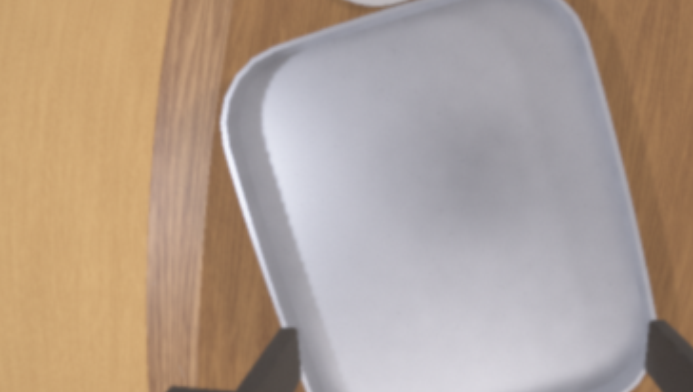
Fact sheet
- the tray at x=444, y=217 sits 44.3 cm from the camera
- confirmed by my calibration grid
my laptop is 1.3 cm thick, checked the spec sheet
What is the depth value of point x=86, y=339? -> 138.6 cm
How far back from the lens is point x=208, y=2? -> 46.5 cm
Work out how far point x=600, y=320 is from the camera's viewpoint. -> 42.7 cm
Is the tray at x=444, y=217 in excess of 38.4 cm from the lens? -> Yep
